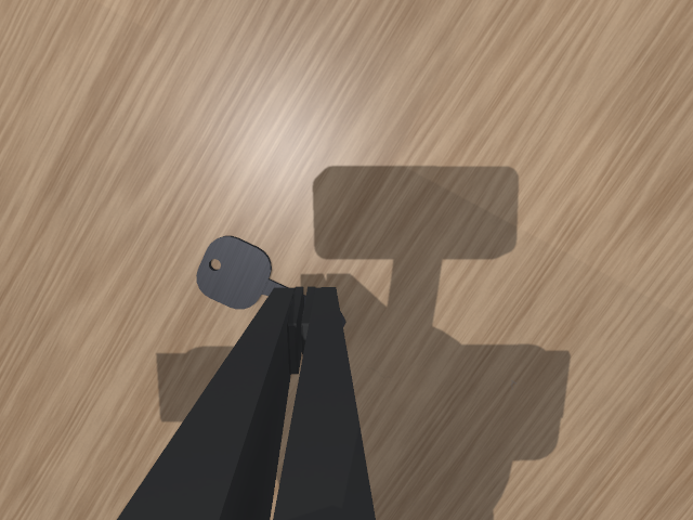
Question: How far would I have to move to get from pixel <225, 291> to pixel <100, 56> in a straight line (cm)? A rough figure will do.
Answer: Approximately 8 cm.

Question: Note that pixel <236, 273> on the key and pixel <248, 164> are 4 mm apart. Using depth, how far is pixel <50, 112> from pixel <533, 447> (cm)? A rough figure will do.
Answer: Approximately 20 cm.

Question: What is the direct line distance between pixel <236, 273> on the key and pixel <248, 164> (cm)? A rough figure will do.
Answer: Roughly 4 cm. The 4 mm figure must have the wrong number or unit.

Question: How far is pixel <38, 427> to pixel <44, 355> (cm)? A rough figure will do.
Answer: Approximately 3 cm.

